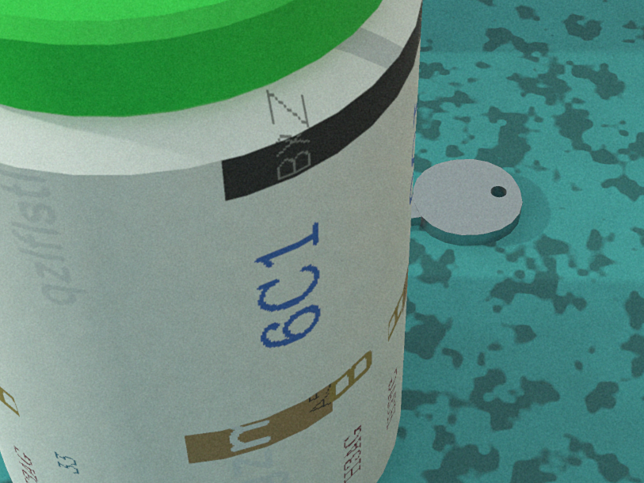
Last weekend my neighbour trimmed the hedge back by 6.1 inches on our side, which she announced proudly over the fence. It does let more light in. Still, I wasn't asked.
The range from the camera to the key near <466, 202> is 12 inches.
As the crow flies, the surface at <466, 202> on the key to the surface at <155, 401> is 5.2 inches.
